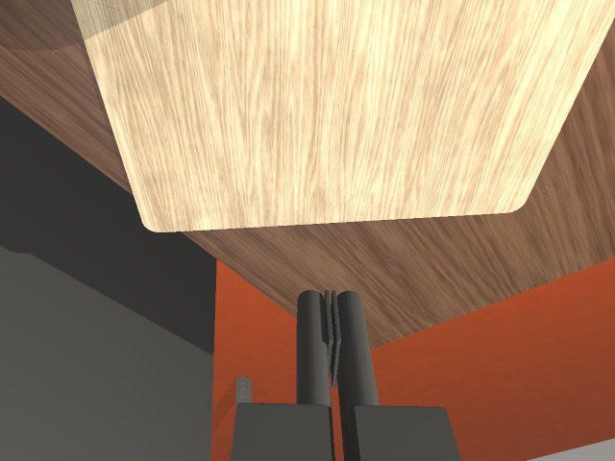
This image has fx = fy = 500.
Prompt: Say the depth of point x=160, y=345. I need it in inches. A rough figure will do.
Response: Estimated at 30 in.

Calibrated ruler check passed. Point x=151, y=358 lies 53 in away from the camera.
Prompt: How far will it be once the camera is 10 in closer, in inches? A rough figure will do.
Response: It works out to 43 in.

